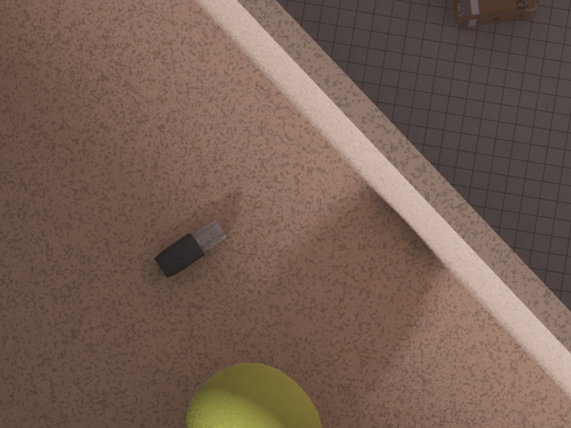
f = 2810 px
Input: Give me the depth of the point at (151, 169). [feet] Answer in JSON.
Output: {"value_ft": 5}
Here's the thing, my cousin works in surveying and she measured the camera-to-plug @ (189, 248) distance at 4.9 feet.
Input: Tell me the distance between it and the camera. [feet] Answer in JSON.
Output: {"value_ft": 4.9}
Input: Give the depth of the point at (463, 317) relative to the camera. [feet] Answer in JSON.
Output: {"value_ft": 4.9}
